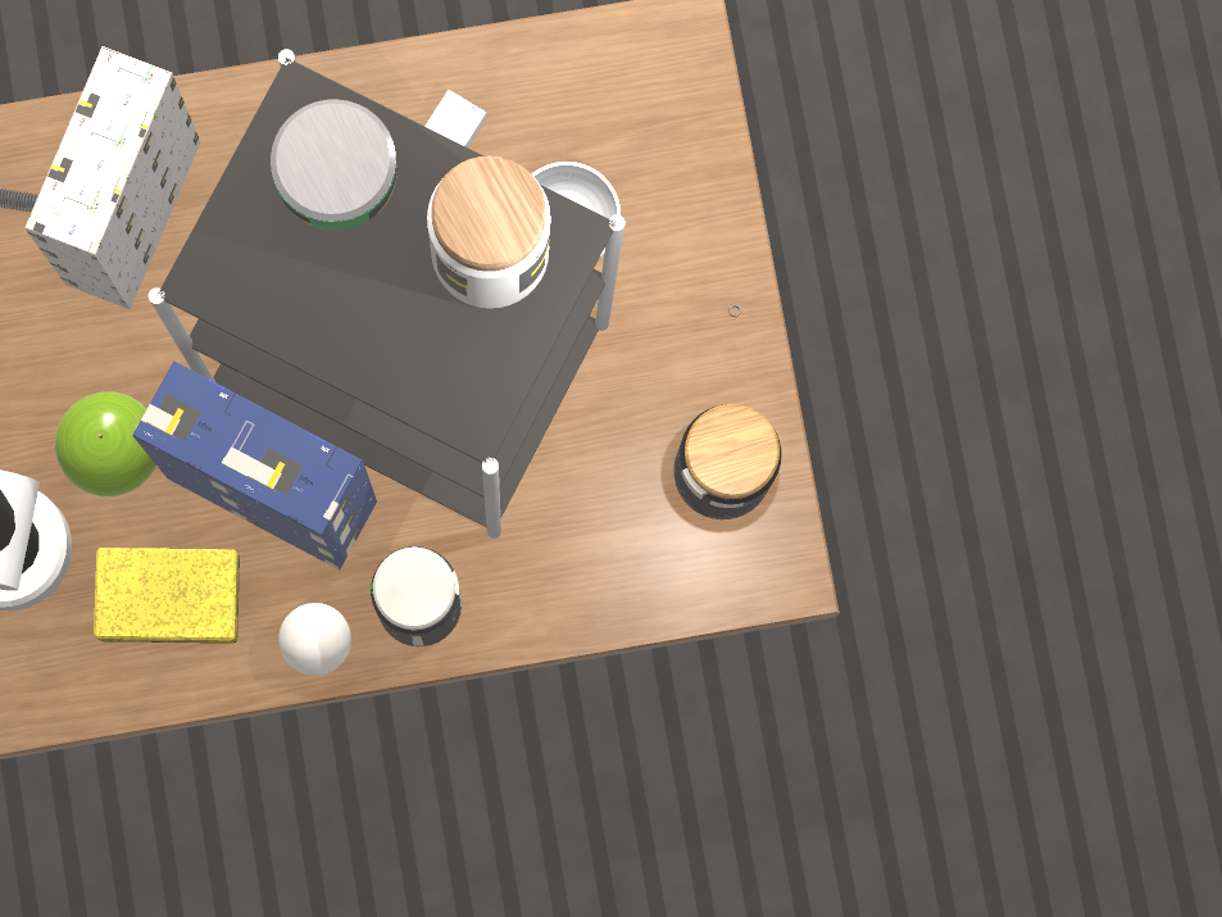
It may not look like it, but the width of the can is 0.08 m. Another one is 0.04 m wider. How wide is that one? 0.12 m.
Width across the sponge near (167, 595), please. Approx. 0.07 m.
